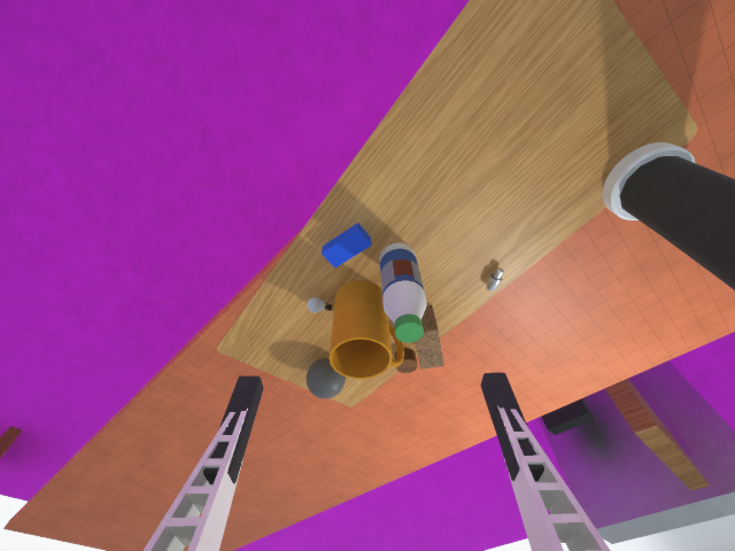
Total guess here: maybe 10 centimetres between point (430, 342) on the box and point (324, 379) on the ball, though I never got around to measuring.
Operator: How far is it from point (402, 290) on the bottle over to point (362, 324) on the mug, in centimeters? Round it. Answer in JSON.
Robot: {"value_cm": 8}
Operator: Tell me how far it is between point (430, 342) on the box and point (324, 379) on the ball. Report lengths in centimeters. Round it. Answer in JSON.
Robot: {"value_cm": 18}
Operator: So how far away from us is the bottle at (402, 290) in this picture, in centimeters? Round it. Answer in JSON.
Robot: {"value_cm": 37}
